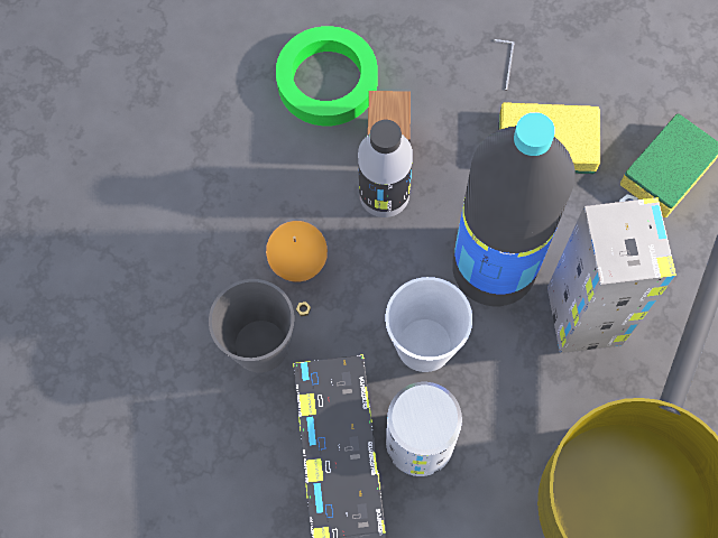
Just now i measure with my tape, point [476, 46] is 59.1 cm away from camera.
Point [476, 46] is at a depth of 59.1 cm.
